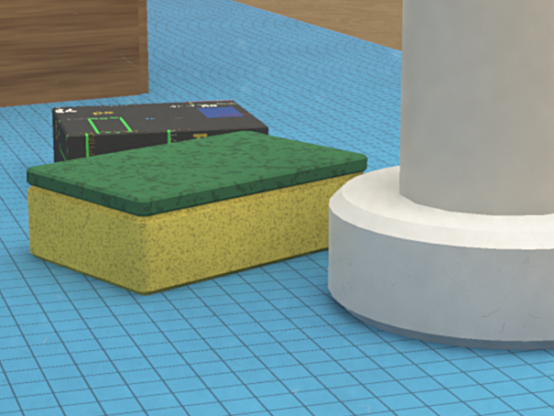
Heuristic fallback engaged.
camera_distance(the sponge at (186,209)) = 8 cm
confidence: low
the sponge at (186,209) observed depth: 47 cm.
